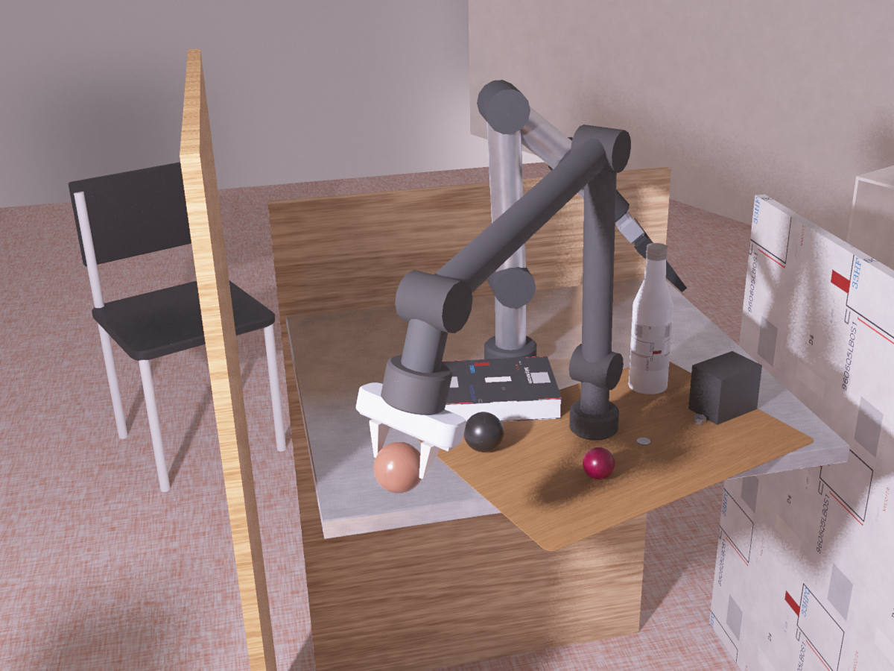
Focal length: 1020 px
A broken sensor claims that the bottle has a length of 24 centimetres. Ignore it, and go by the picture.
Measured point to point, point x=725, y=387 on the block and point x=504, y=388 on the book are 32 centimetres apart.
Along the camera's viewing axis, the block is 147 centimetres out.
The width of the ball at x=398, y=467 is 4.9 centimetres.
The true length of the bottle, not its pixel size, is 23.6 centimetres.
